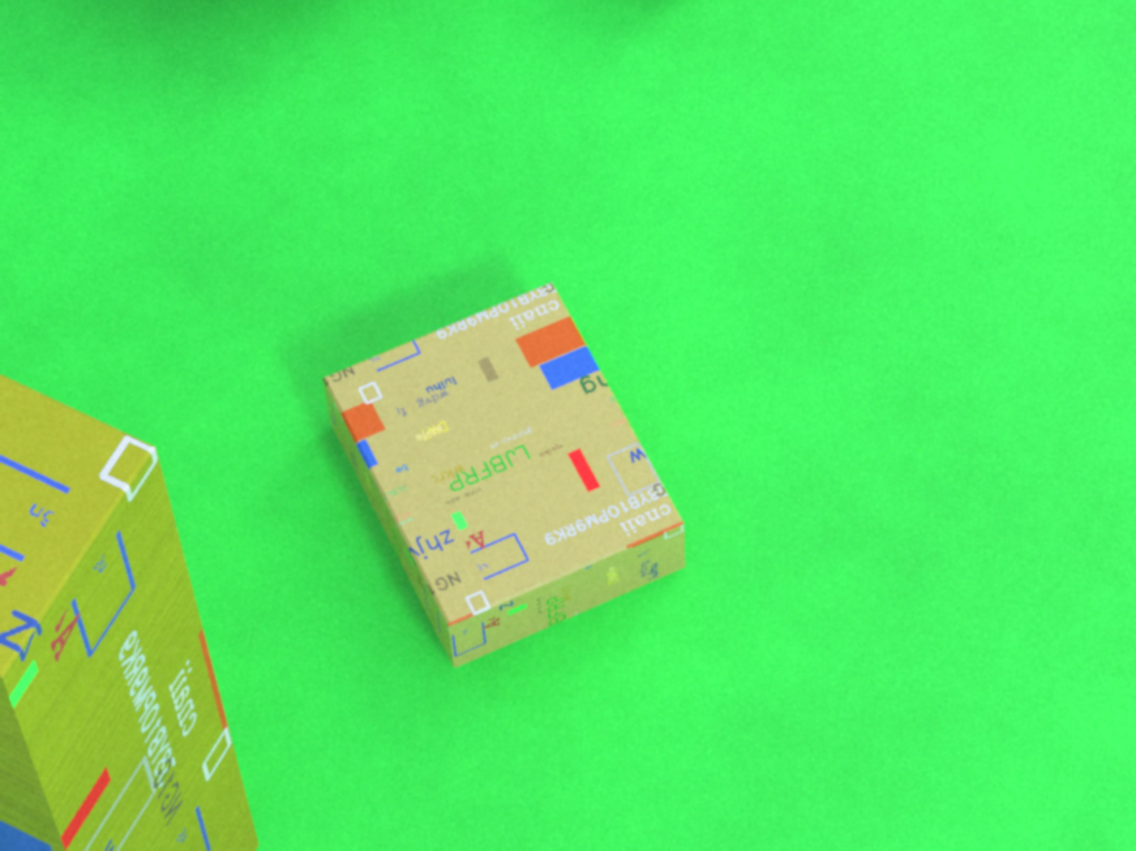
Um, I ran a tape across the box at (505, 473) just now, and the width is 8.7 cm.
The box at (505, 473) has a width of 8.7 cm.
